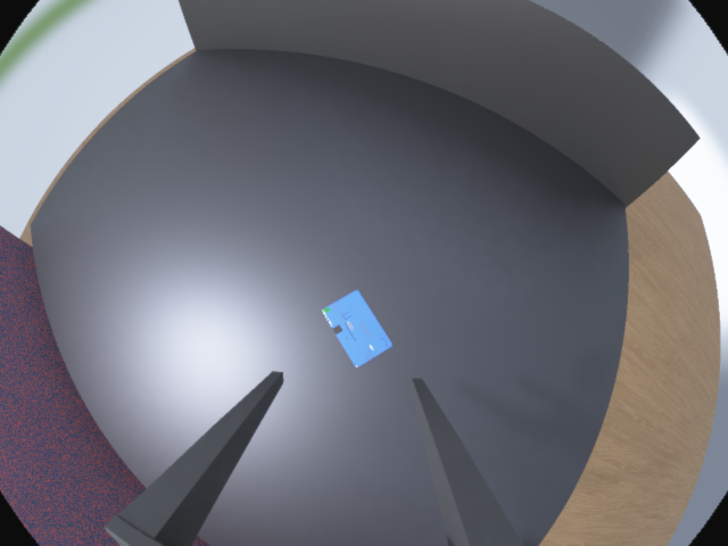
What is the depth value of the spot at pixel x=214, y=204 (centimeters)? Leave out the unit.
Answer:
39.3
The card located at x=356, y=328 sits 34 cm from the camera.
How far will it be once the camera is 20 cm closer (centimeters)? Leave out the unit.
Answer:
14
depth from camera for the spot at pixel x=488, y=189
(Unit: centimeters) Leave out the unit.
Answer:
43.2
